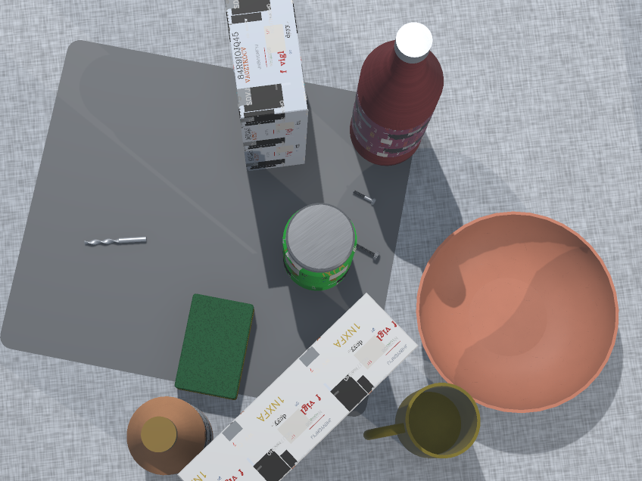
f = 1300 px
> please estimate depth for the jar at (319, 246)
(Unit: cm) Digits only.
120.8
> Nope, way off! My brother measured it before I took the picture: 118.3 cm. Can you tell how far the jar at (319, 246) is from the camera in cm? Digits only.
118.3
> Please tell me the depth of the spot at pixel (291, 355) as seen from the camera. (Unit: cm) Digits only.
129.4
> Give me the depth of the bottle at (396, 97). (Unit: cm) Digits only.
112.3
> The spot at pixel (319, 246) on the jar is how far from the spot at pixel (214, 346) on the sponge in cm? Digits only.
16.3
